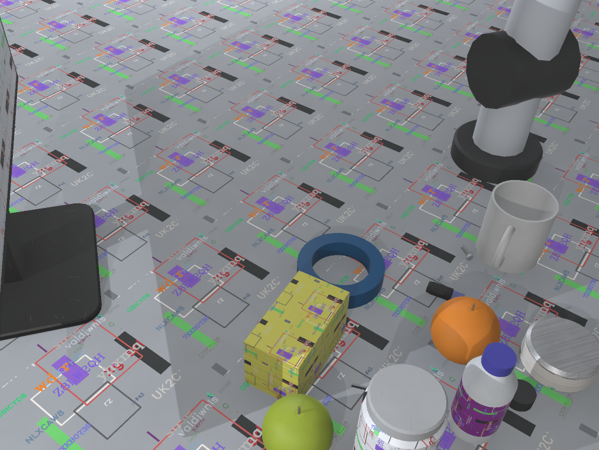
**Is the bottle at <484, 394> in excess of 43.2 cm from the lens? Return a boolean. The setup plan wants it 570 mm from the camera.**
true

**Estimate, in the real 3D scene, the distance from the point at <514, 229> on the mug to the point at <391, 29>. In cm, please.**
73.4

